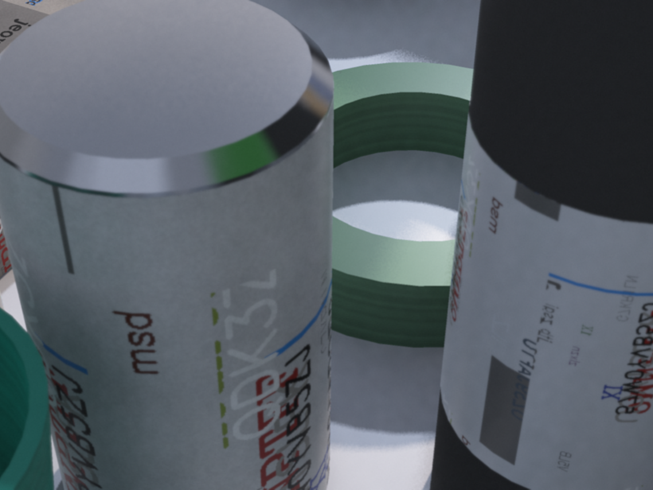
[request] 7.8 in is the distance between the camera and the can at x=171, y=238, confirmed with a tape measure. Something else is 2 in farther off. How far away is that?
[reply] That comes to 9.8 in.
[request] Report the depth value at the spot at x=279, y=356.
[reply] The spot at x=279, y=356 sits 9 in from the camera.
